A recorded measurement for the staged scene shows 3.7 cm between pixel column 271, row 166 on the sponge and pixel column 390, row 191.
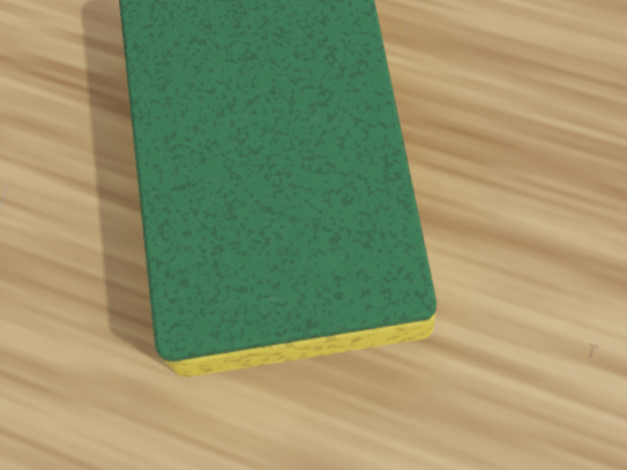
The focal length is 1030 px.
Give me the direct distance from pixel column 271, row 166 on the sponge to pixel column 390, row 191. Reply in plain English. I get 3.7 cm.
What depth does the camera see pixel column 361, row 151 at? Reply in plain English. That's 31.6 cm.
